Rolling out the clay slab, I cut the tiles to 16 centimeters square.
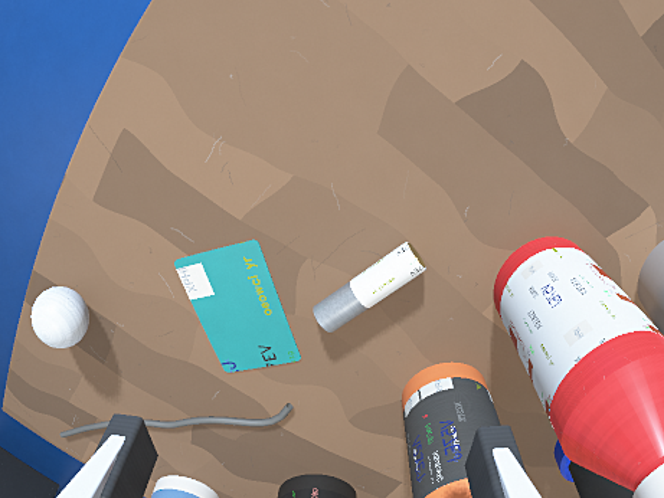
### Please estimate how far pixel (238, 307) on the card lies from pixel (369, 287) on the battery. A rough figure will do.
Around 8 centimeters.

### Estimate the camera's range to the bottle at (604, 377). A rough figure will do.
Around 14 centimeters.

